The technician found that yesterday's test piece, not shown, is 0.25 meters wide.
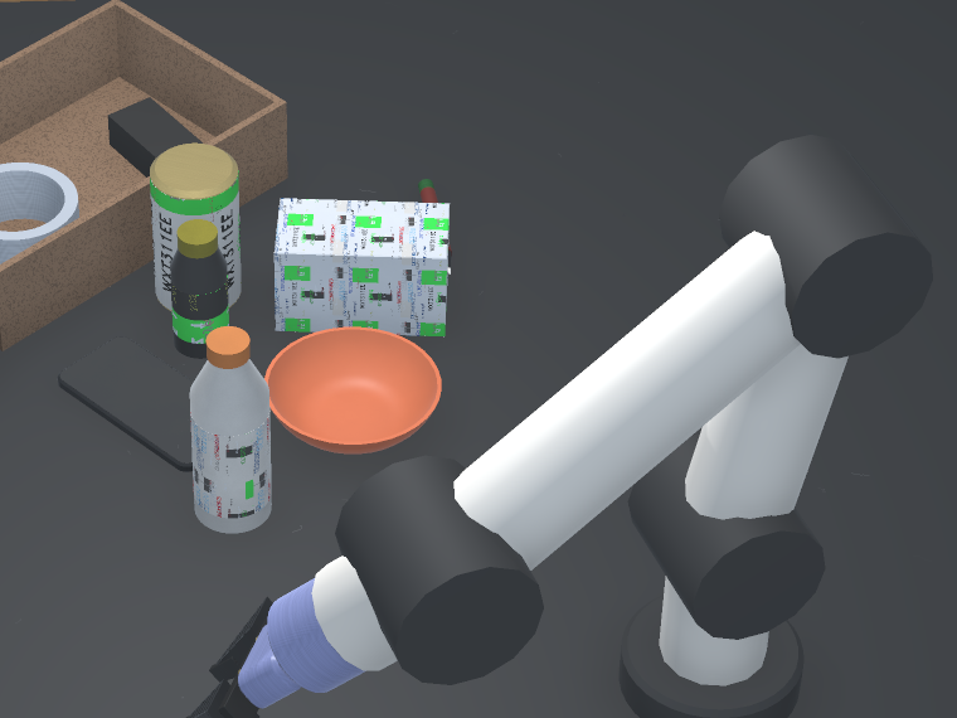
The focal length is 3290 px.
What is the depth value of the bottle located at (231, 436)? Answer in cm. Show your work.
True size ≈ 5.4 cm
Edges: (192, 430), (270, 429)
Size in the image = sqrt((270 - 192)^2 + (430 - 429)^2) = 78 px
Distance from the camera = focal length * true size / size in the image = 3290 * 5.4 / 78 = 227.8 cm
